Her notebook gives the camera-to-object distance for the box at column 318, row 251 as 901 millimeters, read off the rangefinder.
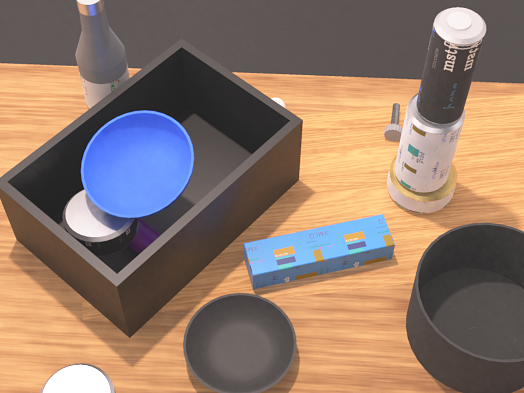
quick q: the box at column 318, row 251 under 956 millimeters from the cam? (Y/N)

Y.

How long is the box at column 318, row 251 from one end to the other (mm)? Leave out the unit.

148

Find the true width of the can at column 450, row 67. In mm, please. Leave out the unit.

43

